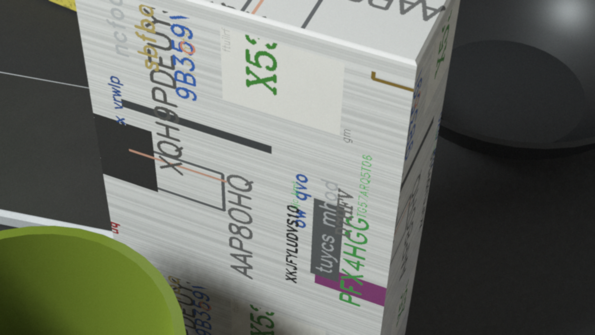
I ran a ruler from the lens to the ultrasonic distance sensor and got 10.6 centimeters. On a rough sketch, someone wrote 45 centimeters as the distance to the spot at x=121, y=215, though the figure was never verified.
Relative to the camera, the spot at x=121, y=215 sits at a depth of 33.2 centimeters.
